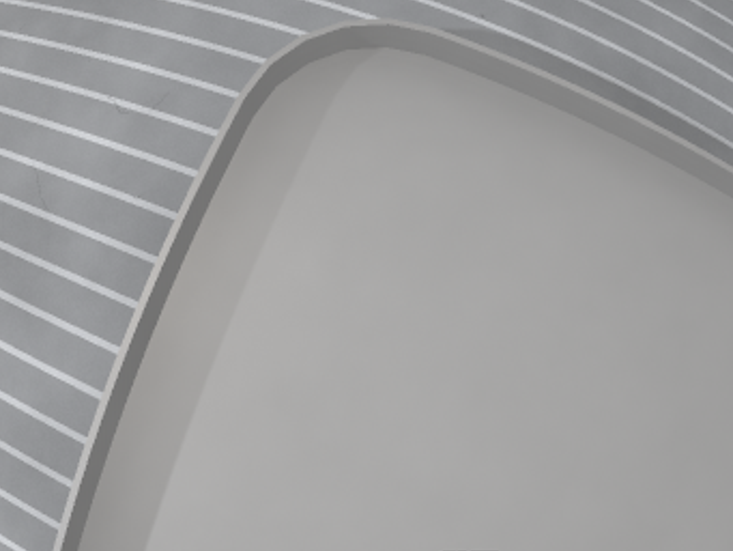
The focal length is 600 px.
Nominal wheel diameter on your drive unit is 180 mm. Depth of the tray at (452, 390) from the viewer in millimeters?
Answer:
Maybe 194 mm.
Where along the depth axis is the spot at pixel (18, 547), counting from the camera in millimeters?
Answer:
Approximately 185 mm.
